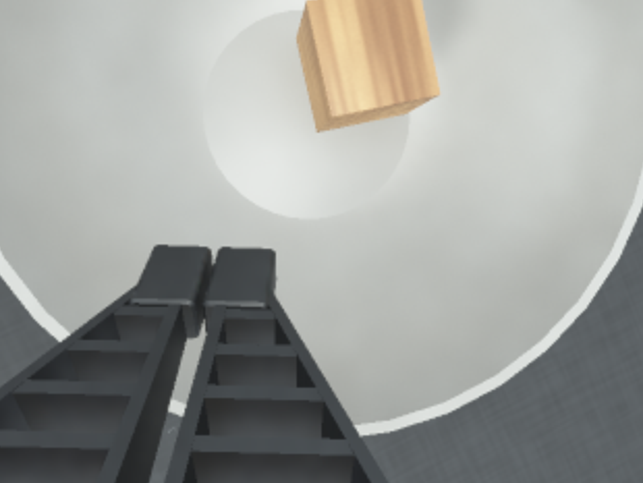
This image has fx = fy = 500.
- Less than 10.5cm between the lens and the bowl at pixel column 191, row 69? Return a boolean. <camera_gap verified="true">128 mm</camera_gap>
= false
